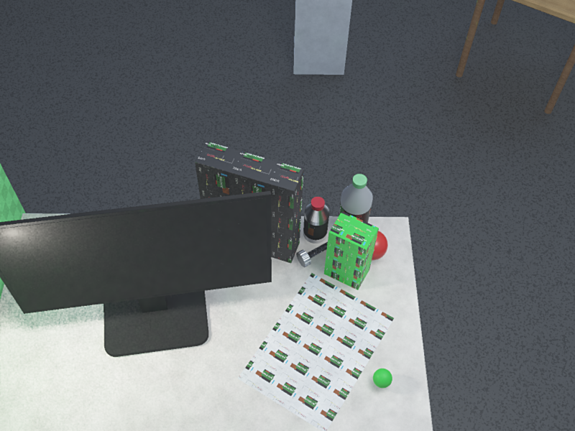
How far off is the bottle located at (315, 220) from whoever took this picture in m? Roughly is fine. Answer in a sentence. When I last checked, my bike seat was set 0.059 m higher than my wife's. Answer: I'd estimate 1.6 m.
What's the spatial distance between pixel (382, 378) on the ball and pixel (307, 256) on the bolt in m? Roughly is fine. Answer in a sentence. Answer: They're about 0.3 m apart.
